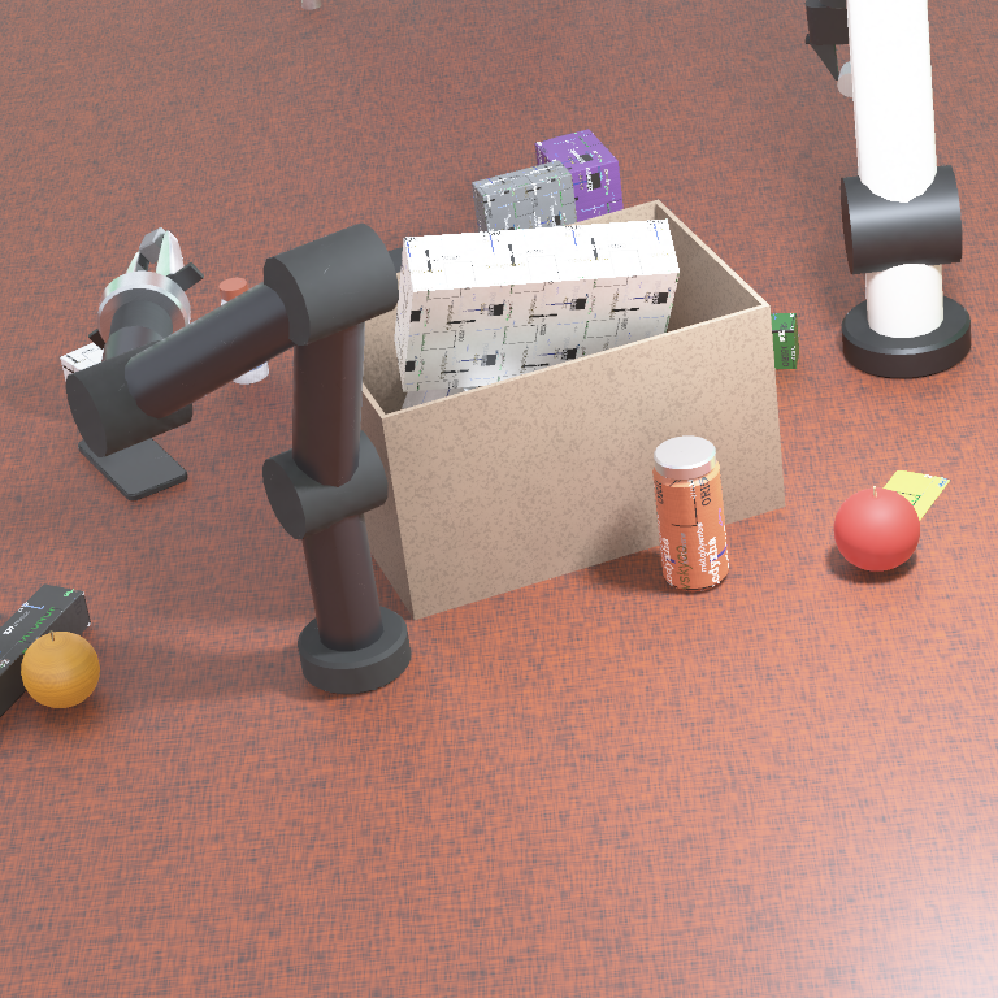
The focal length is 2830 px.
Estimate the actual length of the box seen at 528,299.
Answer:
0.25 m.
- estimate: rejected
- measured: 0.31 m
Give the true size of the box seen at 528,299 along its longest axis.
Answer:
0.31 m.
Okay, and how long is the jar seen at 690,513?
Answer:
0.18 m.
